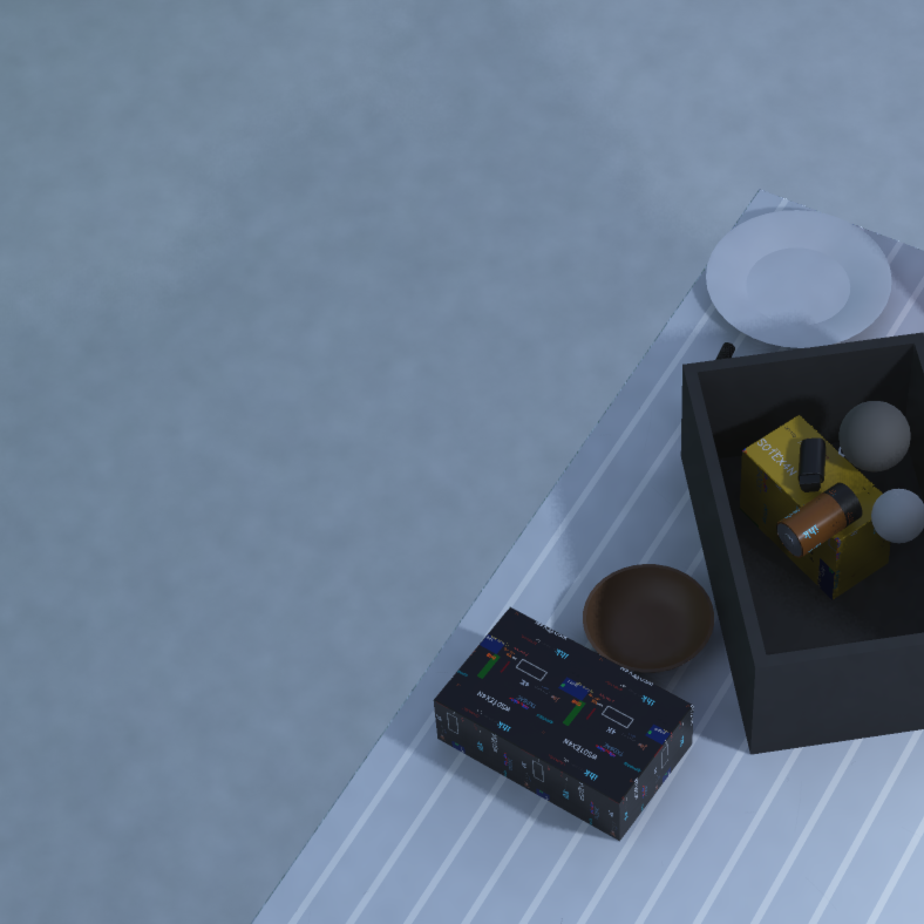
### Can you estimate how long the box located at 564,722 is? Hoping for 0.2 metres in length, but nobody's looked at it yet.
0.18 metres.

